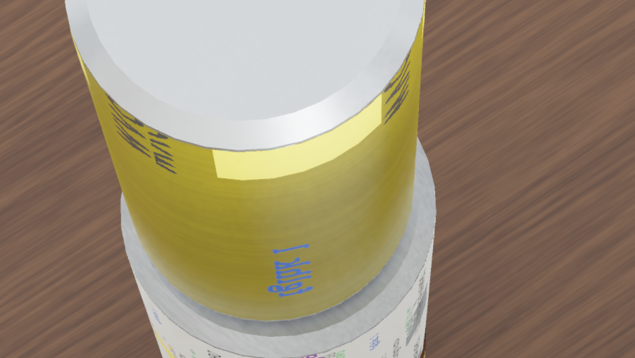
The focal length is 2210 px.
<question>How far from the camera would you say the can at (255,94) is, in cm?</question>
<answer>39.2 cm</answer>
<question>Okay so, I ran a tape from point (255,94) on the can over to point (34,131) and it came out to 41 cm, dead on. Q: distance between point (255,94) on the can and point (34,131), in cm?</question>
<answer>41 cm</answer>
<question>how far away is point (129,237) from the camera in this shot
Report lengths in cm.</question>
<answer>51.2 cm</answer>
